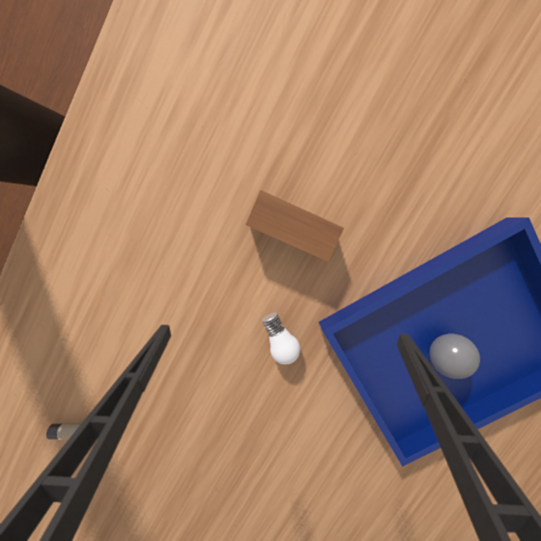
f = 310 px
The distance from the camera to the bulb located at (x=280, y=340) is 279 millimeters.
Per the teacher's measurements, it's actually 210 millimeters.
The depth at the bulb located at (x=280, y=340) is 210 millimeters.
